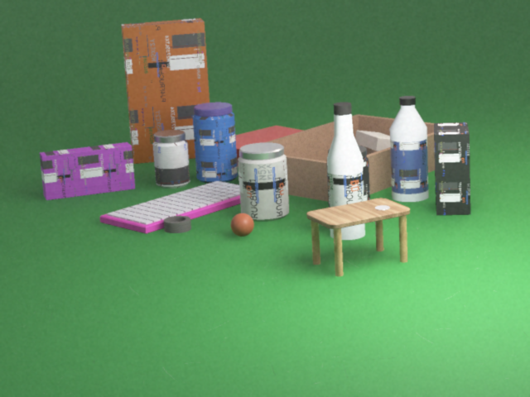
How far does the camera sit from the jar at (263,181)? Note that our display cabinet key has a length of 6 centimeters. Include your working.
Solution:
Actual size ≈ 14.2 cm
Edges: (261, 143), (265, 221)
Size in pixels = √((265 − 261)² + (221 − 143)²) = 78 px
Focal length ≈ 1350 px
Depth = focal length × actual size / size in pixels = 1350 × 14.2 / 78 = 245.8 cm
